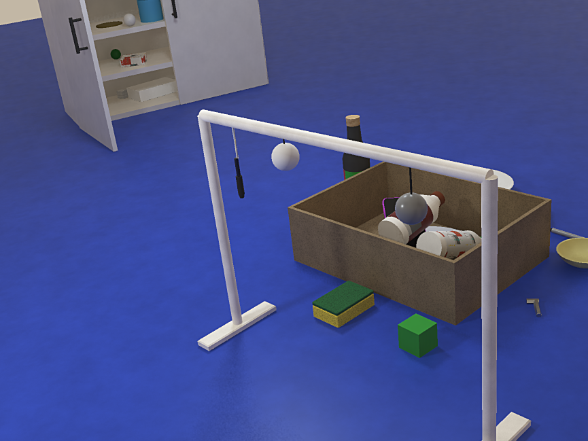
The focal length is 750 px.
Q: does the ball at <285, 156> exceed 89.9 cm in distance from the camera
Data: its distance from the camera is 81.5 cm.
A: no
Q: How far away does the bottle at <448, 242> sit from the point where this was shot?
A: approximately 103.2 cm
